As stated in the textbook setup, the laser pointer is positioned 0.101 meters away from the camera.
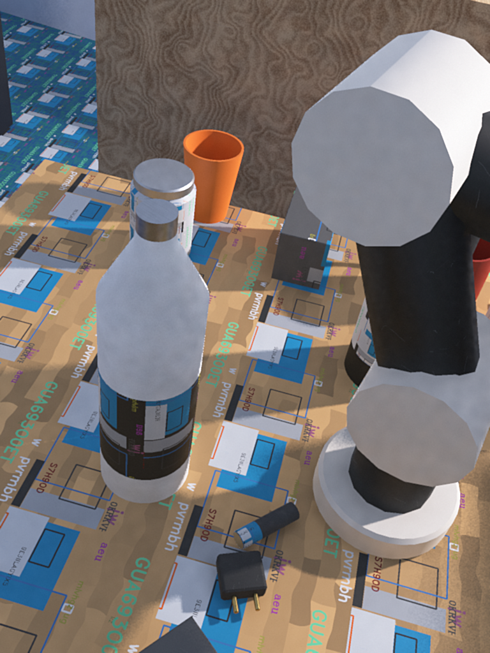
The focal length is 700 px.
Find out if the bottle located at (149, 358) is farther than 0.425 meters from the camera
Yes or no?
yes

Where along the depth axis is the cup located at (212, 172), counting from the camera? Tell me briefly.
0.94 meters or so.

